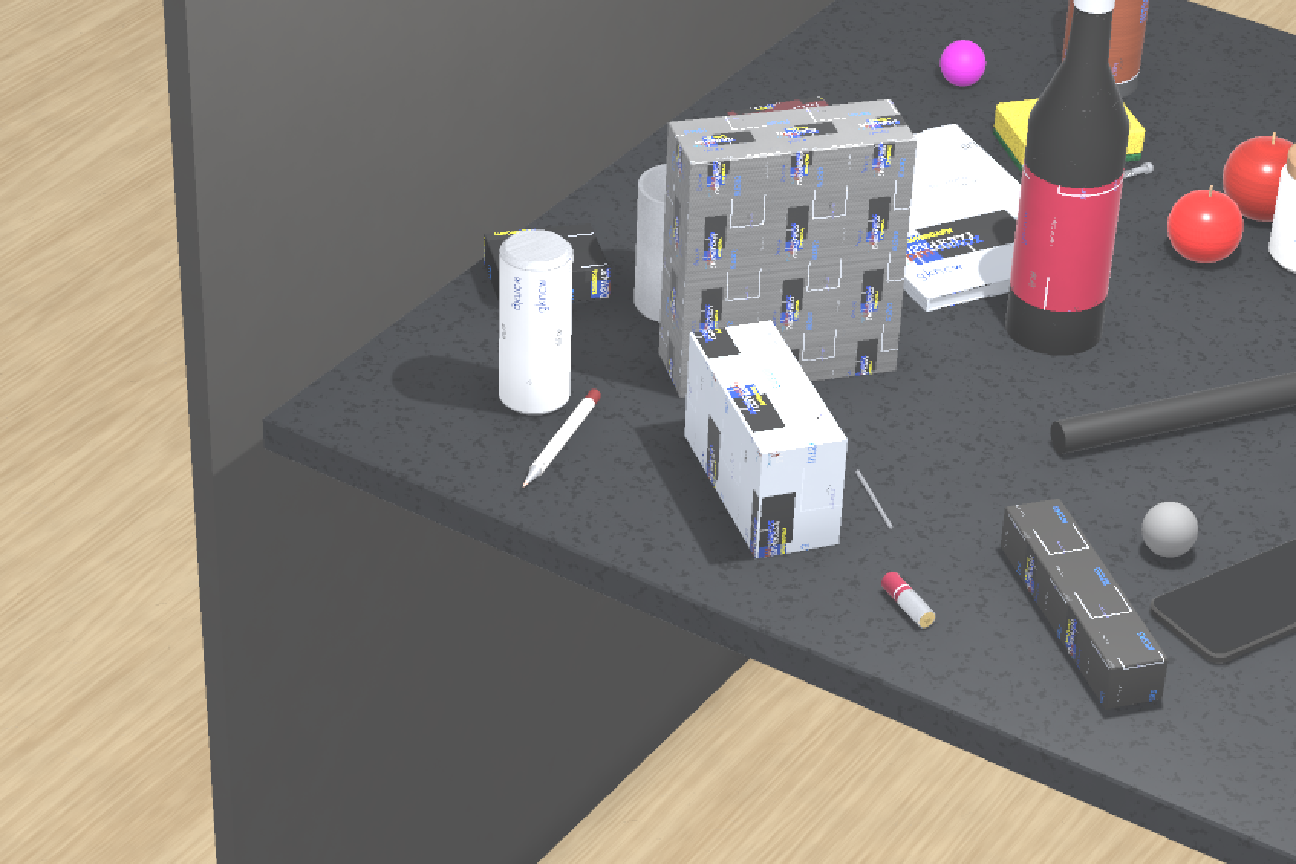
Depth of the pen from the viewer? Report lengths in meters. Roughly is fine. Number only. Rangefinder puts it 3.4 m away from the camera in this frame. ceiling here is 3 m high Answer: 3.4
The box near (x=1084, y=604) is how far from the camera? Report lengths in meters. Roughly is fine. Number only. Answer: 3.2
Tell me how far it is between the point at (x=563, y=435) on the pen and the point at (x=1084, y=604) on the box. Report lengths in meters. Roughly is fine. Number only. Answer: 0.6
